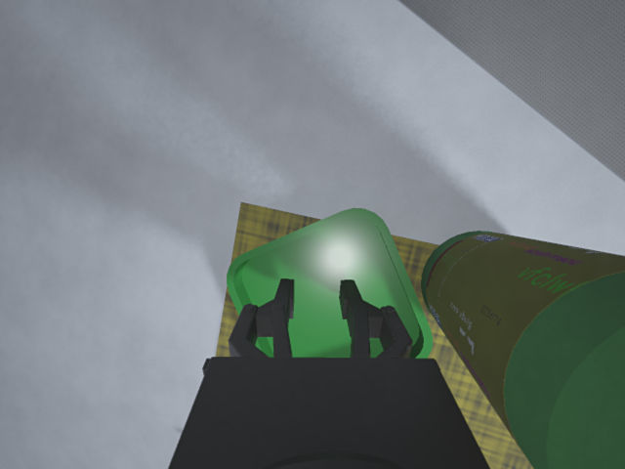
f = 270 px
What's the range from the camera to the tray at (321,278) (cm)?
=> 17.9 centimeters
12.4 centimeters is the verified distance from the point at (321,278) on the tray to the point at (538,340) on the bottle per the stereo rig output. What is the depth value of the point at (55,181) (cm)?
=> 21.3 centimeters
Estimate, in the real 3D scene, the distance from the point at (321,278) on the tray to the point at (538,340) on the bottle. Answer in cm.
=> 12.4 centimeters
